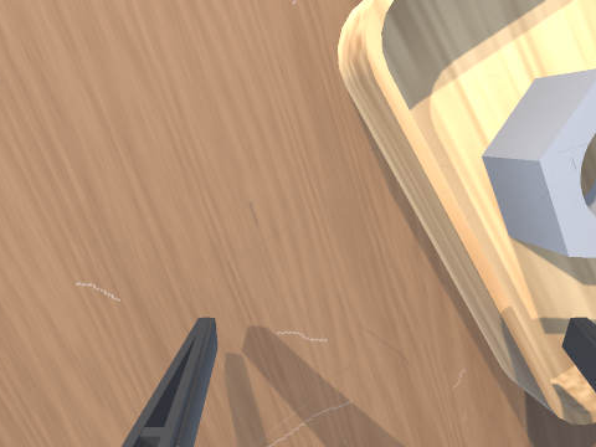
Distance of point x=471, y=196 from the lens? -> 0.112 metres
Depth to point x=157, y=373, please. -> 0.108 metres
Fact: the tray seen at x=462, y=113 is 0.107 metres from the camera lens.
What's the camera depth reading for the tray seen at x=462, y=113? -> 0.107 metres
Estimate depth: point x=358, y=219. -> 0.11 metres
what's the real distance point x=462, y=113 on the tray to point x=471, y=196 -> 0.02 metres
